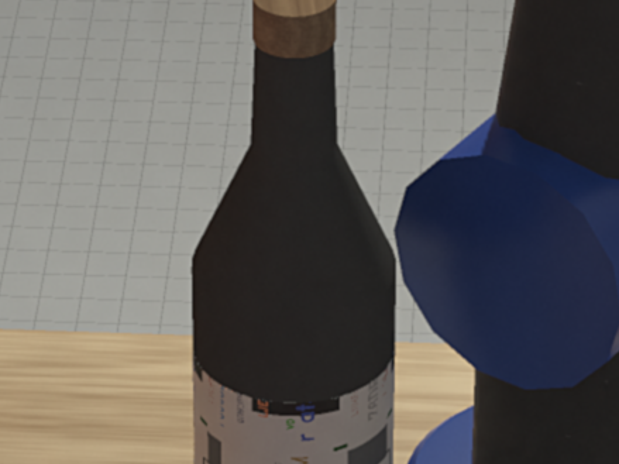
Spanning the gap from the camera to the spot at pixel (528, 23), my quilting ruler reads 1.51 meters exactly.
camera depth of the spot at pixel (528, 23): 1.51 meters
